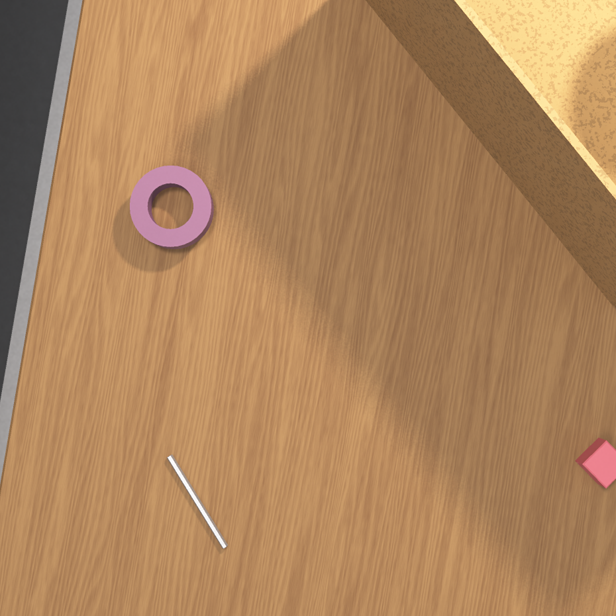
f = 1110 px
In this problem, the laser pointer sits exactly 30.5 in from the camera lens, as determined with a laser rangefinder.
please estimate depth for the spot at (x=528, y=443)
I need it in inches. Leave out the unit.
30.9
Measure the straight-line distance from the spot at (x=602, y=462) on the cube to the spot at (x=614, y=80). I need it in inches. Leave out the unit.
10.6
